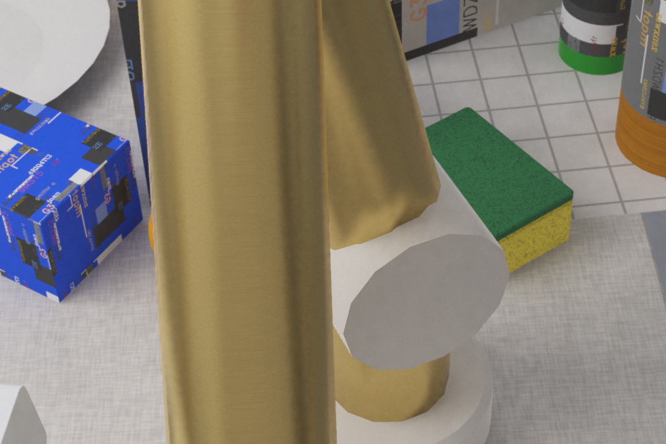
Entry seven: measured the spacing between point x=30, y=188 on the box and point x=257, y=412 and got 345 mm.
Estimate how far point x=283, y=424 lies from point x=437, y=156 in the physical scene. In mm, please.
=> 369 mm.
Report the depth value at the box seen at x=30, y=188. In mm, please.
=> 827 mm.
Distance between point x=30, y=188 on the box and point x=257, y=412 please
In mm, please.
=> 345 mm.
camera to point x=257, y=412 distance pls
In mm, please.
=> 523 mm.
